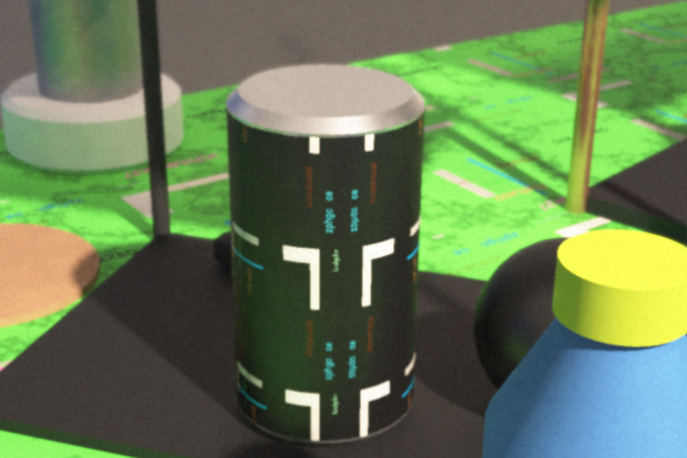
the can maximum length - 13.3 cm
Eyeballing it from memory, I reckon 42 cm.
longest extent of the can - 13.3 cm
